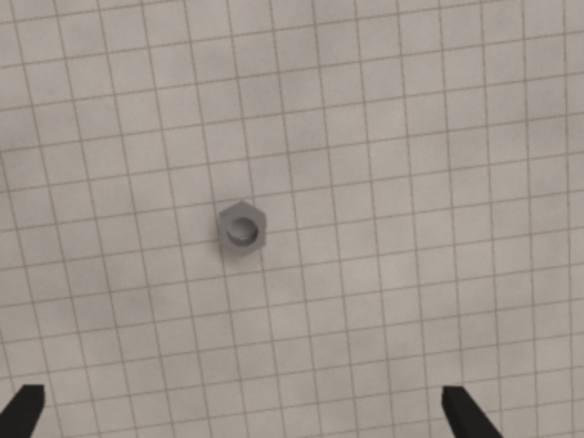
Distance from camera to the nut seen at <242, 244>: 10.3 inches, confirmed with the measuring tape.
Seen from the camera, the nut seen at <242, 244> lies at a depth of 10.3 inches.
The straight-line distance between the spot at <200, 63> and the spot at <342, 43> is 1.7 inches.
